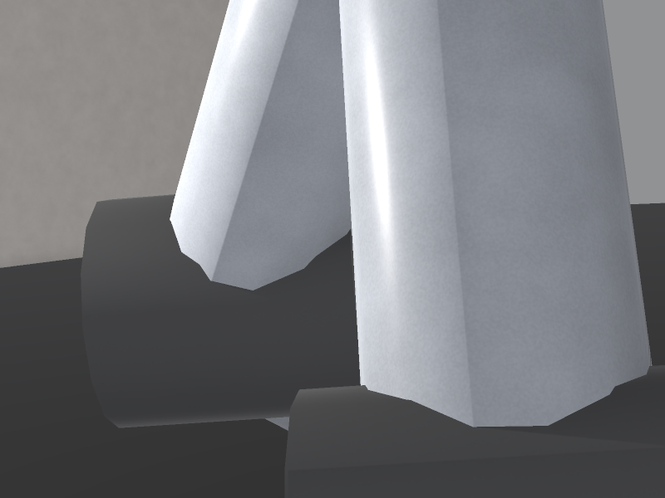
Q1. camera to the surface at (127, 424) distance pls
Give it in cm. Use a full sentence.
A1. The camera depth at the surface at (127, 424) is 48.7 cm.

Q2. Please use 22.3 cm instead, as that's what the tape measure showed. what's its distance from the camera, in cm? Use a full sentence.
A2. The depth of the surface at (127, 424) is 22.3 cm.

